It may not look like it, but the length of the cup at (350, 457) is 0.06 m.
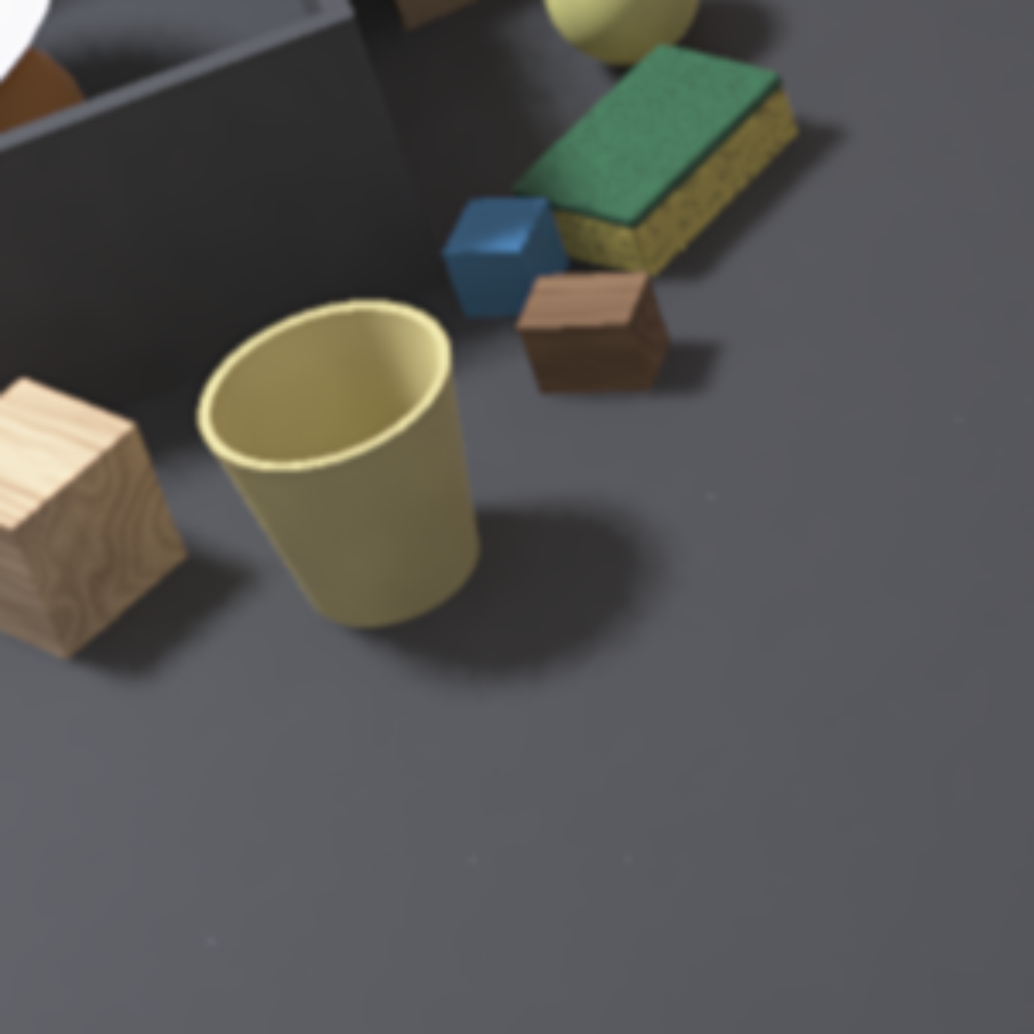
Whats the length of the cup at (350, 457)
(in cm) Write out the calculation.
True size = 6.0 cm (your figure)
Answer: 6.0 cm
